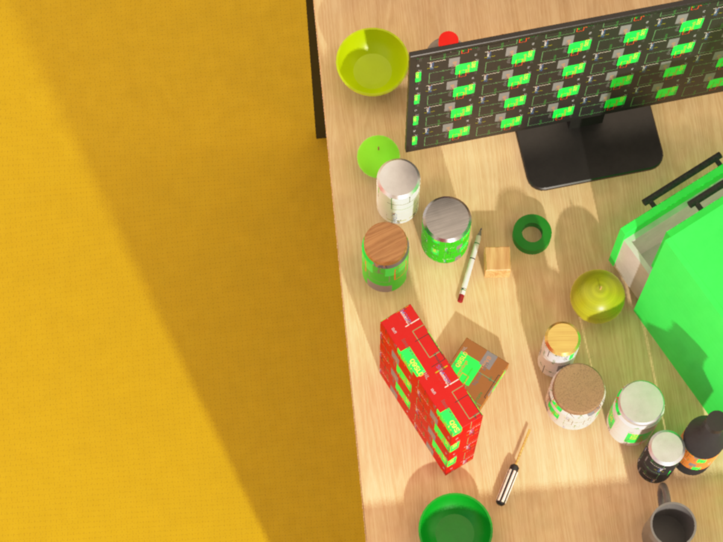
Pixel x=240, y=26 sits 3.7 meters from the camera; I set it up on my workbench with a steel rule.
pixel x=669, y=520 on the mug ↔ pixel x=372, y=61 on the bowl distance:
0.78 meters
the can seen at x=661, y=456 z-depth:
2.53 meters
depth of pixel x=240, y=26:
3.7 meters
